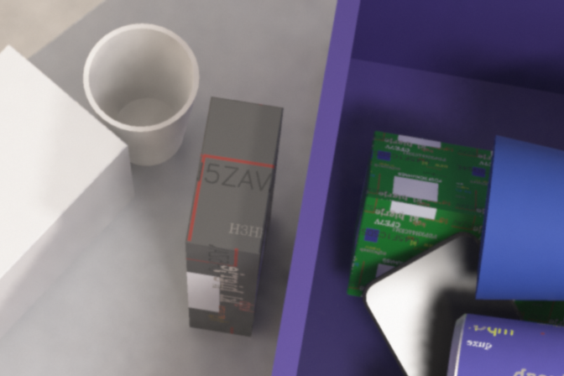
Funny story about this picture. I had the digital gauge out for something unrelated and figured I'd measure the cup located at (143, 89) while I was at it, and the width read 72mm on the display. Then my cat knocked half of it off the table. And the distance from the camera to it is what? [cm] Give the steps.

Real size = 7.2 cm, as given
Edges: (102, 123), (193, 54)
Size in pixels = sqrt((193 - 102)**2 + (123 - 54)**2) = 114 px
Focal length ~ 1680 px
Distance = focal length * real size / size in pixels = 1680 * 7.2 / 114 = 106.1 cm
